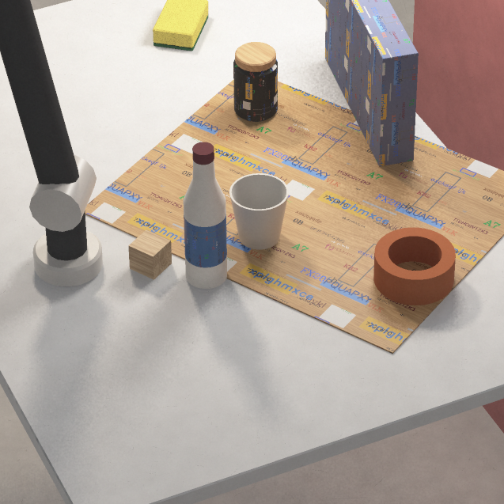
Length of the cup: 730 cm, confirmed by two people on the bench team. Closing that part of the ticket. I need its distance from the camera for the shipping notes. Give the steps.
730 cm can't be right, so I'll go by the picture.
Actual size: about 11.0 cm
Opposite edges: (259, 173), (259, 248)
Size in pixels = 248 - 173 = 75 px
Focal length: about 2290 px
Distance = focal length * actual size / size in pixels = 2290 * 11.0 / 75 = 335.9 cm
